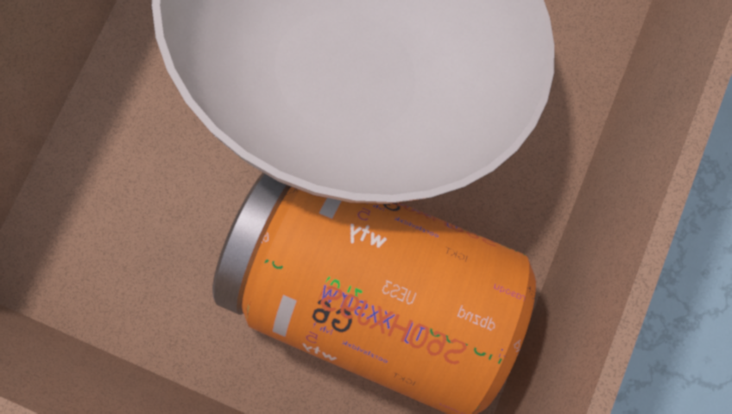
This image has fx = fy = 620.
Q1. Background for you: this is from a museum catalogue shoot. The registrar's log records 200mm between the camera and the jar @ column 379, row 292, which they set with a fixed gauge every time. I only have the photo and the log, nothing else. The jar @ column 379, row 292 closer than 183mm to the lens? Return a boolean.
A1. false

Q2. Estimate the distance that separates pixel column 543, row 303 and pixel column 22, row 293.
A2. Straight line: 217mm.

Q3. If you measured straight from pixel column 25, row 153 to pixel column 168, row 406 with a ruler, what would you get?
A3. 125mm

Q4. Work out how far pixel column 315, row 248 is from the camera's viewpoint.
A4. That's 202mm.

